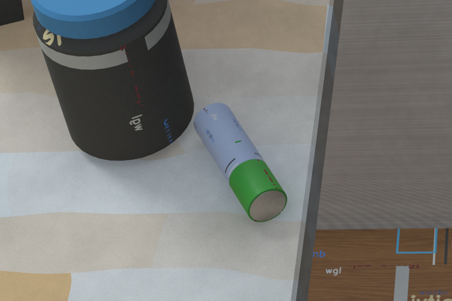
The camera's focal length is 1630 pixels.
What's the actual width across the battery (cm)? 2.1cm
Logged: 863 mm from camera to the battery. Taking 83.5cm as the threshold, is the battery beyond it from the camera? Yes
